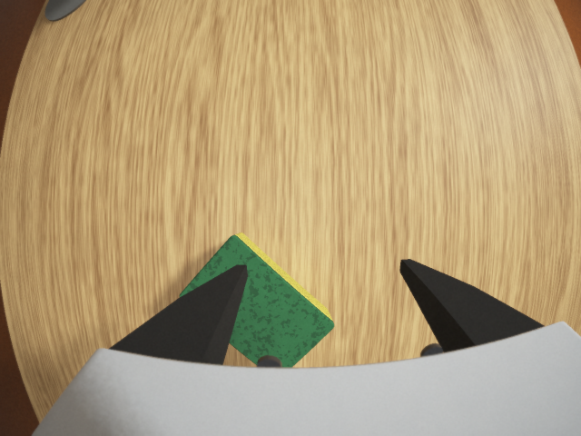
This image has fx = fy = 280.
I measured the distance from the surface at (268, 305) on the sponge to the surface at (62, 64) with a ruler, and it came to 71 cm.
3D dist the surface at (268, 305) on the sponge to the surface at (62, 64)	71 cm.
